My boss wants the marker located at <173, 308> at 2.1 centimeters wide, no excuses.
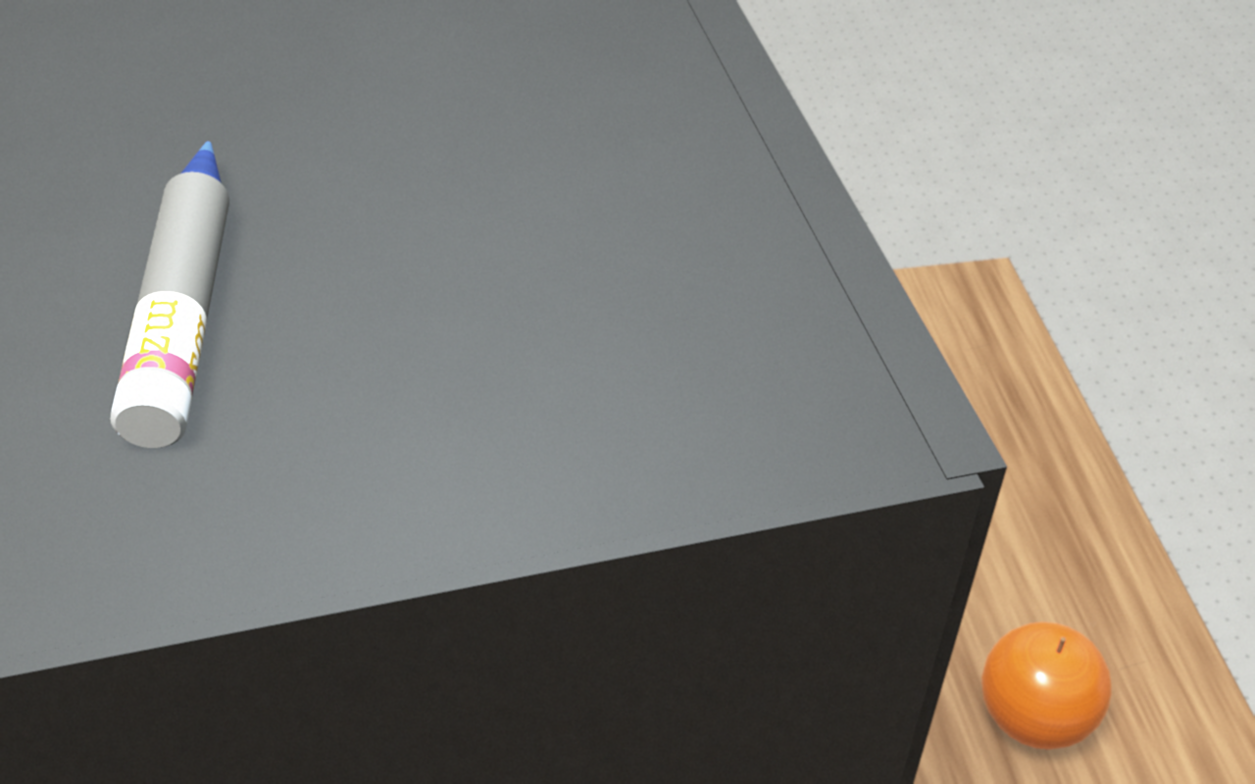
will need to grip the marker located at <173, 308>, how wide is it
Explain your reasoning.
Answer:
Depth ≈ 32.9 cm
Edges: (141, 287), (210, 301)
Apparent span = sqrt((210 - 141)^2 + (301 - 287)^2) = 70 px
Focal length ≈ 1610 px
Physical span = depth * apparent span / focal length = 32.9 * 70 / 1610 = 1.4 cm
